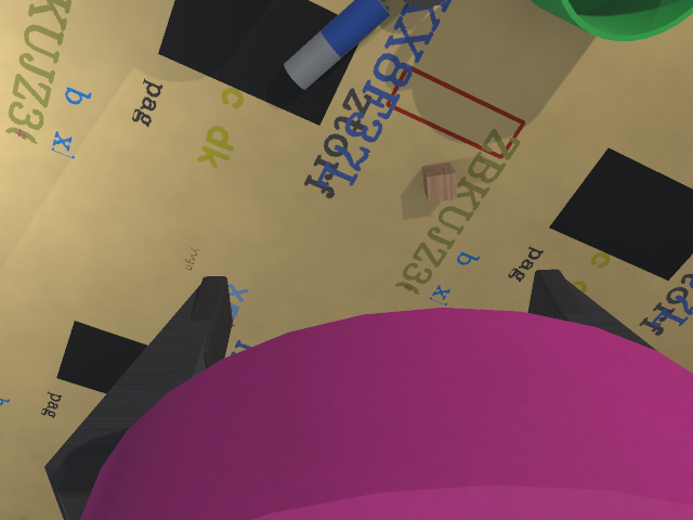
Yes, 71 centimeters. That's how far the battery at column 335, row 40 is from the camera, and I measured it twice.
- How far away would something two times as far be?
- 142 centimeters.
